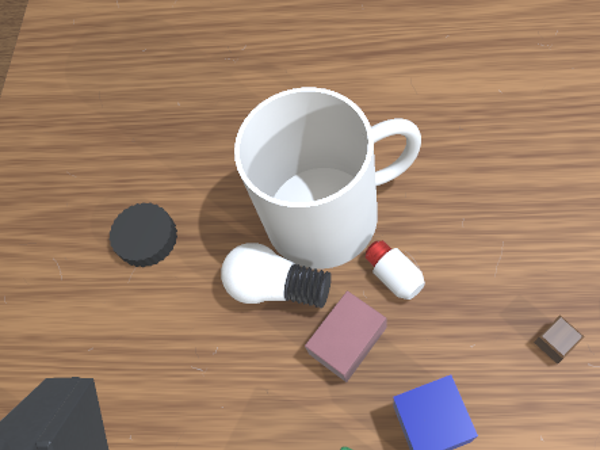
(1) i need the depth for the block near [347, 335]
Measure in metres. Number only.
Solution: 0.399
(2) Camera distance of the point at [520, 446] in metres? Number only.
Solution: 0.38
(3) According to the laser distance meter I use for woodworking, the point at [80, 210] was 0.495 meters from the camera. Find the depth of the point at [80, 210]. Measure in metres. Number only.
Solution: 0.495
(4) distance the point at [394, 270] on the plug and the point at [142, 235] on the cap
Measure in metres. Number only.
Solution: 0.185
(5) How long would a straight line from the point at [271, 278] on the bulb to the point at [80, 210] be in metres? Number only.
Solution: 0.178
